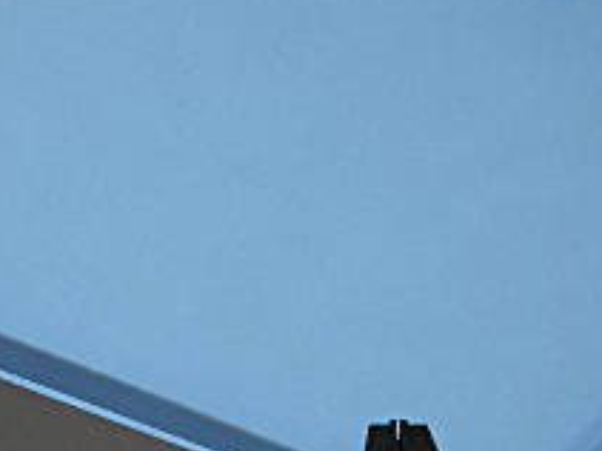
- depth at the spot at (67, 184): 213 millimeters.
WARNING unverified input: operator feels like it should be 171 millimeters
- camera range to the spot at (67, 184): 213 millimeters.
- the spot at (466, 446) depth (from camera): 254 millimeters.
